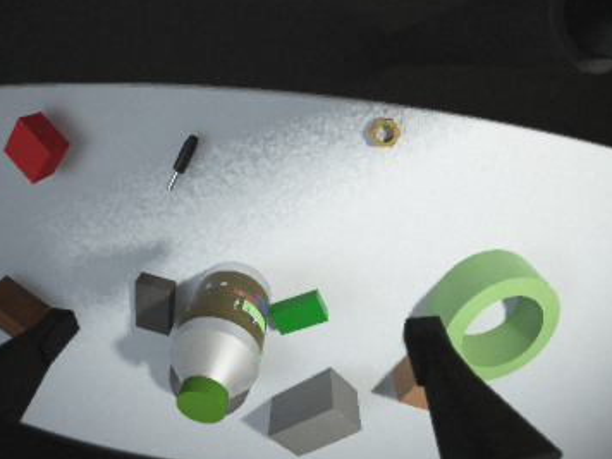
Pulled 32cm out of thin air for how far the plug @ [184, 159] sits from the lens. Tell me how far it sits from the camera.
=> 26.5cm.
